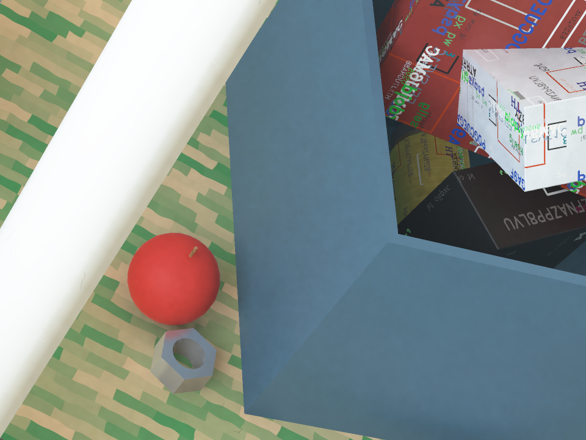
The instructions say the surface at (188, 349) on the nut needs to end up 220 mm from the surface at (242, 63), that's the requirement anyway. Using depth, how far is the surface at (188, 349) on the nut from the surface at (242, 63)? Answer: From the surface at (188, 349) on the nut to the surface at (242, 63) it is 259 mm.
